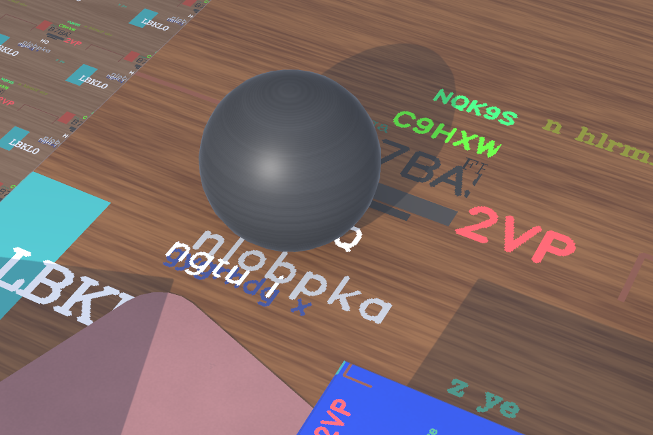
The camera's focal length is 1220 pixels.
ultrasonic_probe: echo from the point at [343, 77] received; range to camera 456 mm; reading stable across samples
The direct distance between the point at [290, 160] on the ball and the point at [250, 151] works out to 12 mm.
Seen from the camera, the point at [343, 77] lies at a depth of 456 mm.
